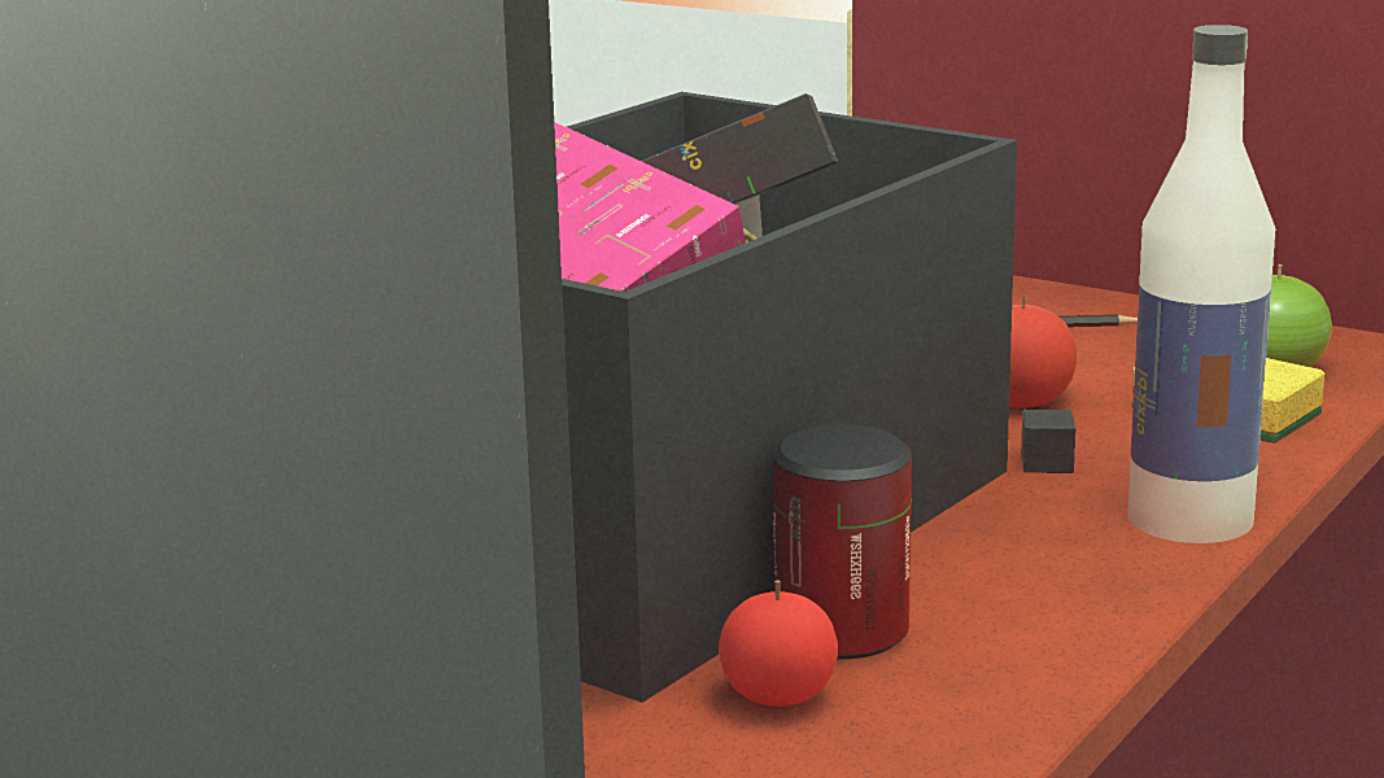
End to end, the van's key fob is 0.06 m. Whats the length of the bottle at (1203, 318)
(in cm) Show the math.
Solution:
Depth ≈ 125.8 cm
Edge pixels: (1191, 542), (1219, 24)
Apparent size = √((1219 − 1191)² + (542 − 24)²) = 519 px
Focal length ≈ 2170 px
Physical size = depth × apparent size ÷ focal length = 125.8 × 519 ÷ 2170 = 30.1 cm
